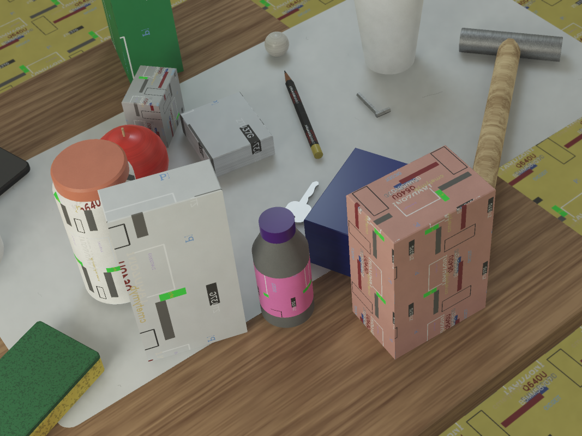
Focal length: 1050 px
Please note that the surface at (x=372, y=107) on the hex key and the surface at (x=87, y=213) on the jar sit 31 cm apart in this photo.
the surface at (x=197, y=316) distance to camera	75 cm.
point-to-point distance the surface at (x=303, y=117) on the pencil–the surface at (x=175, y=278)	26 cm.
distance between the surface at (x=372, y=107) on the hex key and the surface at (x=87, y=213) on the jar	31 cm.
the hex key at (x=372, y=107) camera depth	93 cm.
